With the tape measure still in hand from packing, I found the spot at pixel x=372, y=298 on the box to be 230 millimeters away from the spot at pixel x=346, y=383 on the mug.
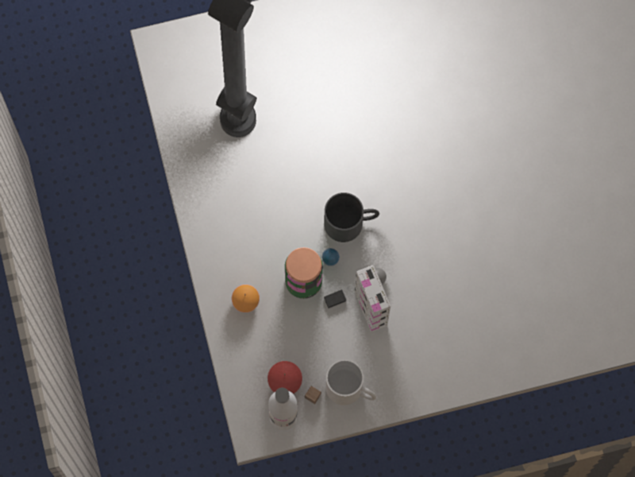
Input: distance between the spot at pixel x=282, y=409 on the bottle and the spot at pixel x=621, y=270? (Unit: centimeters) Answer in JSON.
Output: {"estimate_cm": 84}
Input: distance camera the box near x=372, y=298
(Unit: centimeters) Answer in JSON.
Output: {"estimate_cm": 415}
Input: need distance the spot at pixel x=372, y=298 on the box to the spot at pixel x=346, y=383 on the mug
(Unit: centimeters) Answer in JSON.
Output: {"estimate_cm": 23}
